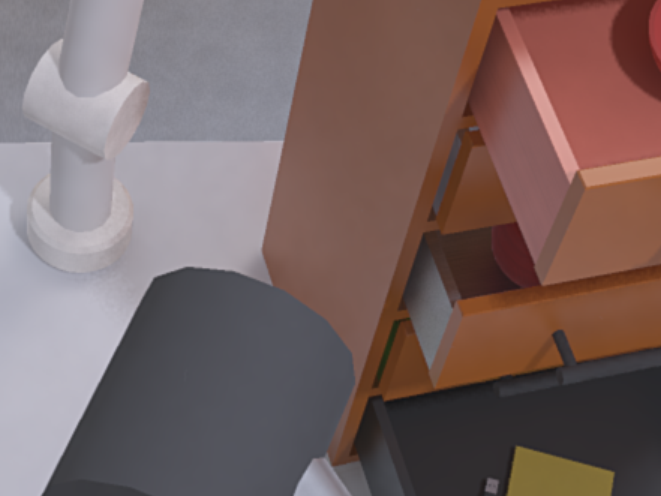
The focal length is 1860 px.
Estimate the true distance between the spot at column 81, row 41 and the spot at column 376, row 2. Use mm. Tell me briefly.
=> About 256 mm, straight-line.
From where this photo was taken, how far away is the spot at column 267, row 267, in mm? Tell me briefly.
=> Somewhere near 1493 mm.
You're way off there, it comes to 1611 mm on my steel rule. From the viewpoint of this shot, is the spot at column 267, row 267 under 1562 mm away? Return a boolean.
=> false
